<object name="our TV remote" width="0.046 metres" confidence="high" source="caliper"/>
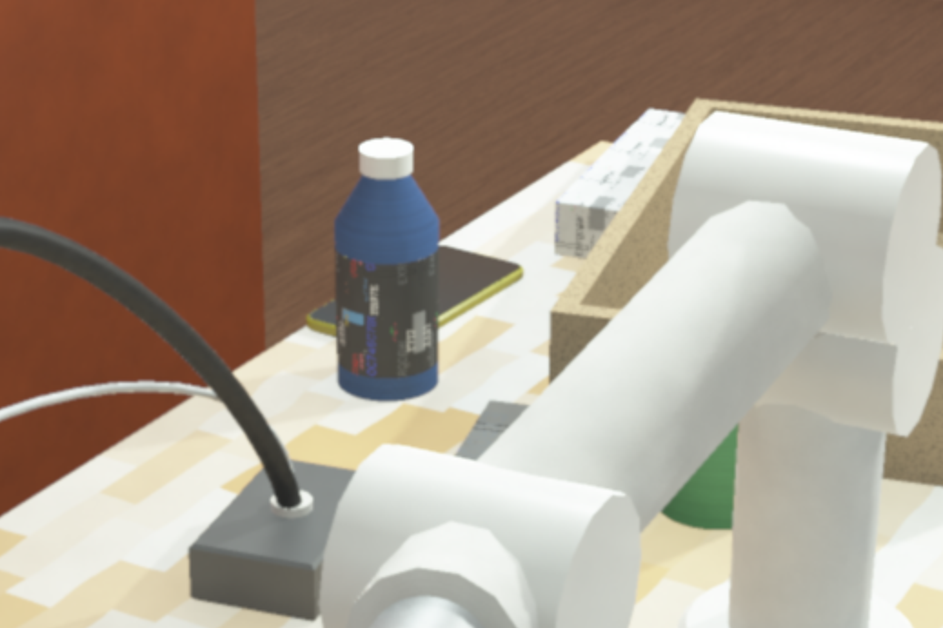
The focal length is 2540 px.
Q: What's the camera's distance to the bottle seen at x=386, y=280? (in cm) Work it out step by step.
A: Real span ~ 5.9 cm
Edge pixels: (335, 270), (438, 270)
Span in pixels = 438 - 335 = 103 px
Distance from the camera = focal length * real span / span in pixels = 2540 * 5.9 / 103 = 145.5 cm
